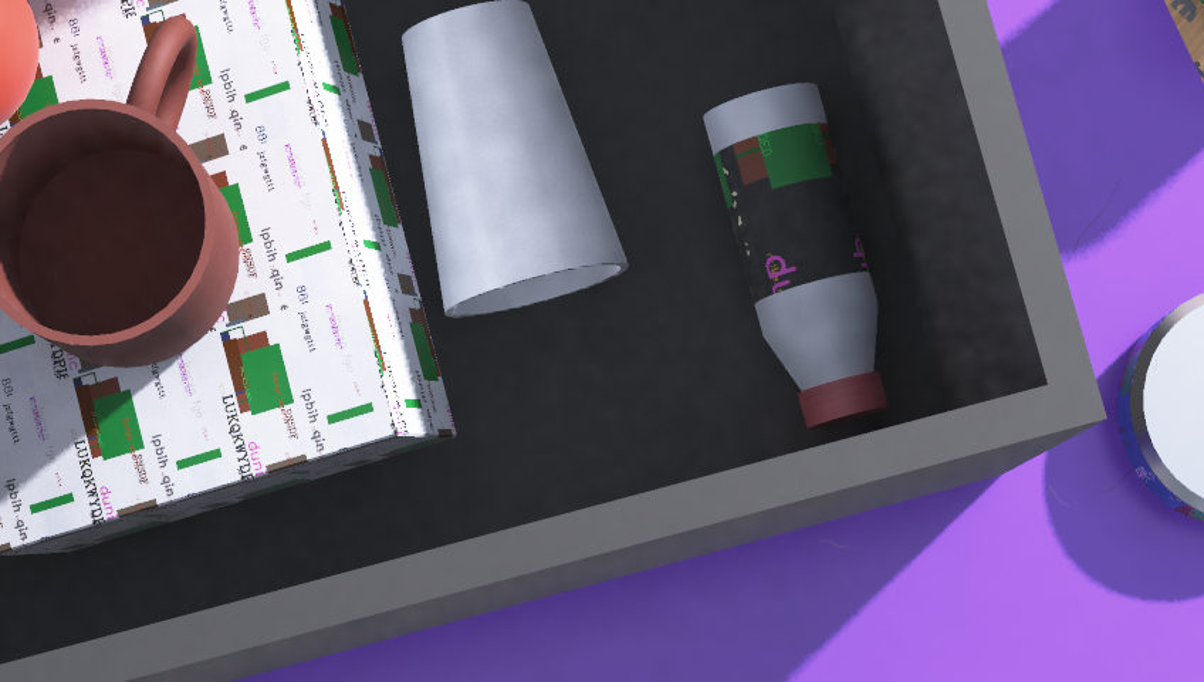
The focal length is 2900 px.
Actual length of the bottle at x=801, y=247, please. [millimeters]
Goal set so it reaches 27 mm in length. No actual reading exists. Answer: Roughly 121 mm at its longest.
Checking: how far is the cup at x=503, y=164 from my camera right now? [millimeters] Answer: Depth: 1004 mm.
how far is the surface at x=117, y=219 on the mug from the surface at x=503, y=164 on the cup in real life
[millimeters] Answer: Looks like 134 mm.
